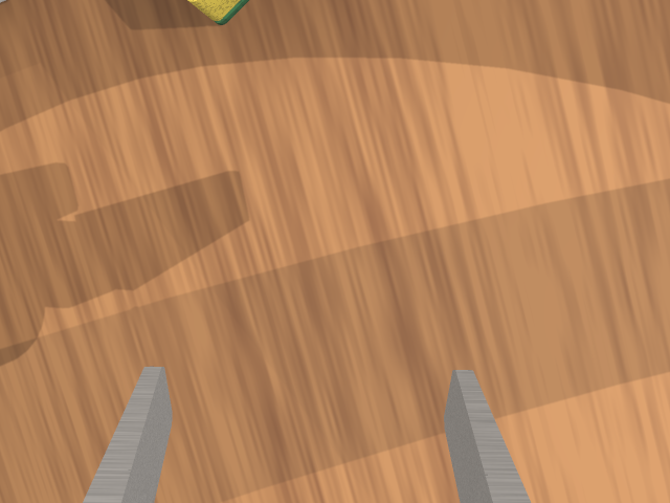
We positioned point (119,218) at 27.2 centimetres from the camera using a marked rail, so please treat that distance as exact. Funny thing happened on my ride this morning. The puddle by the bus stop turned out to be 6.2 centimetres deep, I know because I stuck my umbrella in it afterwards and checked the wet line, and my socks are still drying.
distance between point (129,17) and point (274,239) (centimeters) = 11.3
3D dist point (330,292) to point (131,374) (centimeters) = 10.1
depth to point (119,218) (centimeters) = 27.2
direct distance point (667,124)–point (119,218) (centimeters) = 22.8
